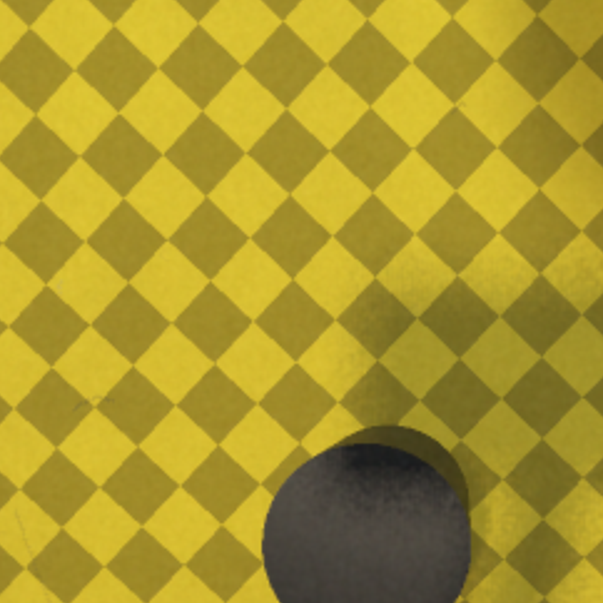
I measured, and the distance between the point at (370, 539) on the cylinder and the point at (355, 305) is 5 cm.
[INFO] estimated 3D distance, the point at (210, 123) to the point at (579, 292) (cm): 7
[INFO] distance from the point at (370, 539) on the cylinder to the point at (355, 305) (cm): 5
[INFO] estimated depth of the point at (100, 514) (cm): 16
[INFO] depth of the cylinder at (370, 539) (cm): 11
